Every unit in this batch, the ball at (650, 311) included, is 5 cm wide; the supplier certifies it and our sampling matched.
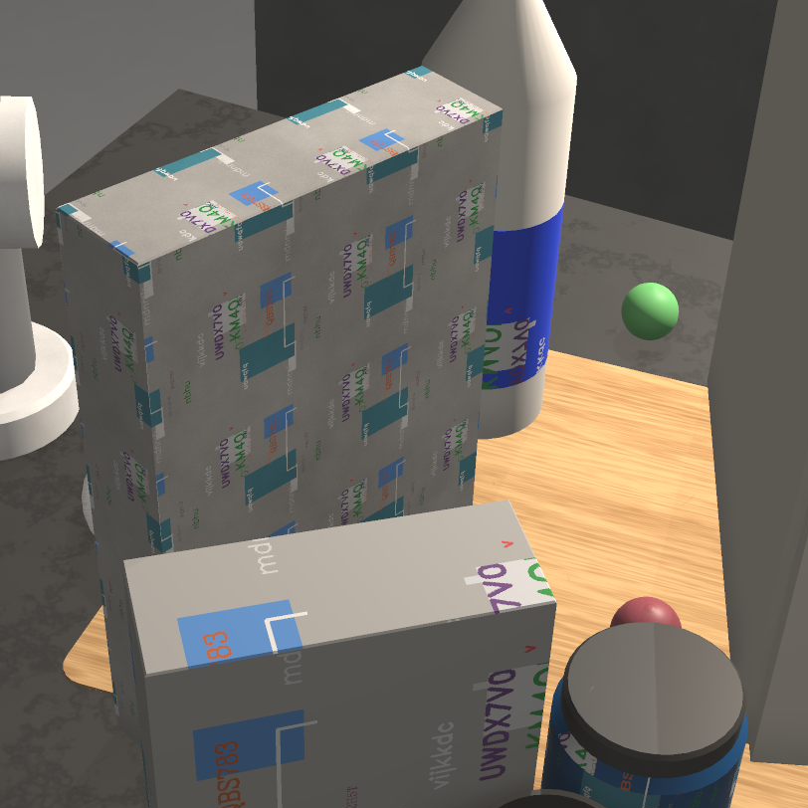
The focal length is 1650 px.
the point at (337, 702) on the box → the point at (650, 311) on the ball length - 69 cm
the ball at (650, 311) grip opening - 5 cm
